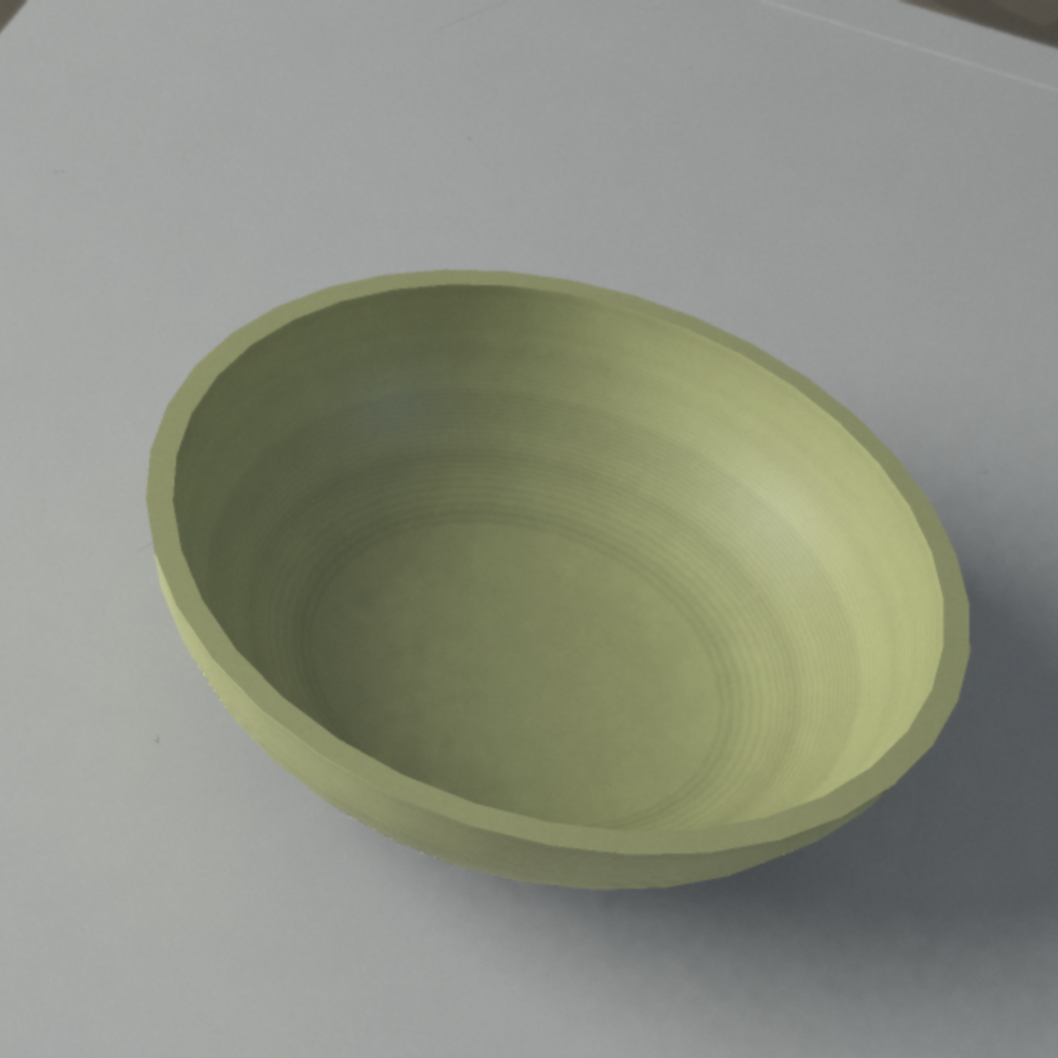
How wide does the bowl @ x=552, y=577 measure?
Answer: Maybe 0.093 meters.
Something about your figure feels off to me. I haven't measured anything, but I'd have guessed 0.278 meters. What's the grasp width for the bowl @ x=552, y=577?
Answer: That'd be about 0.093 meters.
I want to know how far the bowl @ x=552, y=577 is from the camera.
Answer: Depth: 0.293 meters.
